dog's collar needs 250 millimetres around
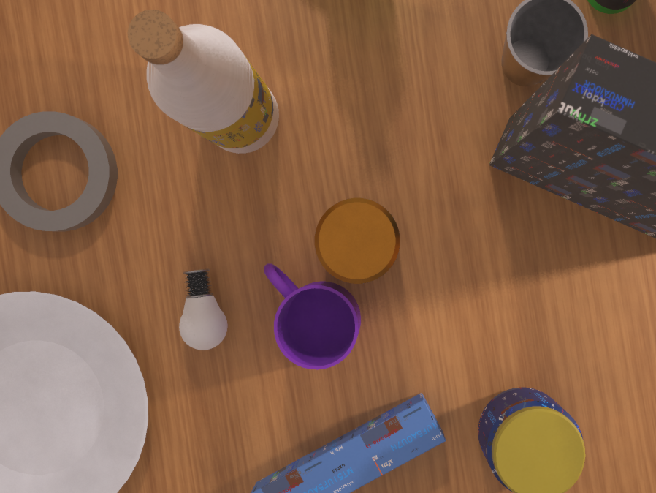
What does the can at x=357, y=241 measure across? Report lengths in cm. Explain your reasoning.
Distance ≈ 68.0 cm
Edge pixels: (315, 241), (399, 241)
Size in the image = 399 − 315 = 84 px
Focal length ≈ 790 px
Physical size = distance × size in the image / focal length = 68.0 × 84 / 790 = 7.2 cm
